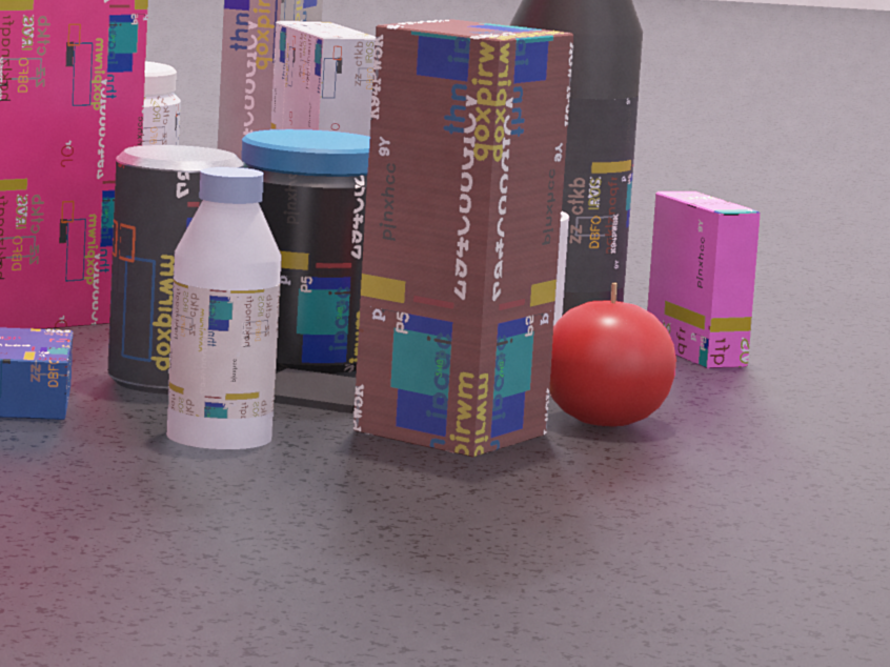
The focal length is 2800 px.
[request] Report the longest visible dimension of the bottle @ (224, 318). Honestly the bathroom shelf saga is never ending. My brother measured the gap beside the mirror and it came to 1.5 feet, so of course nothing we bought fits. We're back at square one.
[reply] 0.4 feet
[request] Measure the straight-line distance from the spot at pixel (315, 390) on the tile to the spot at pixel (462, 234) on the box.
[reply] 0.5 feet
